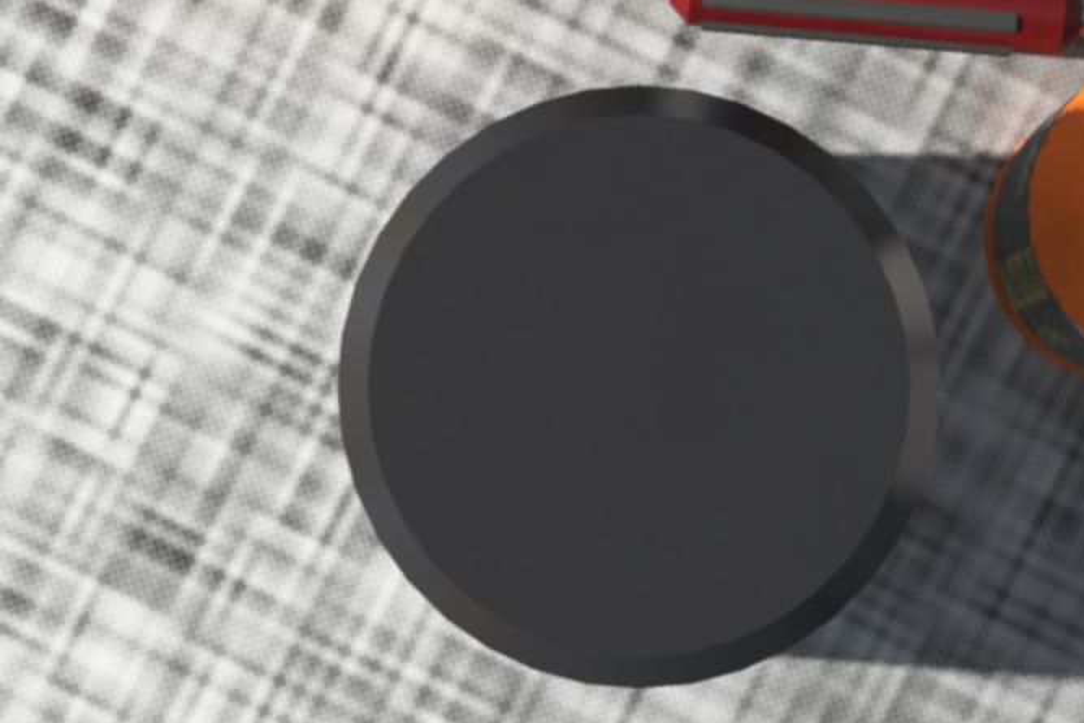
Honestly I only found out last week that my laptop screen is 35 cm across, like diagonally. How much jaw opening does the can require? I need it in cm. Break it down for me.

Distance from the camera ≈ 45.5 cm
Opposite edges: (427, 174), (852, 599)
Apparent span = √((852 − 427)² + (599 − 174)²) = 601 px
Focal length ≈ 3720 px
Actual span = distance from the camera × apparent span ÷ focal length = 45.5 × 601 ÷ 3720 = 7.4 cm
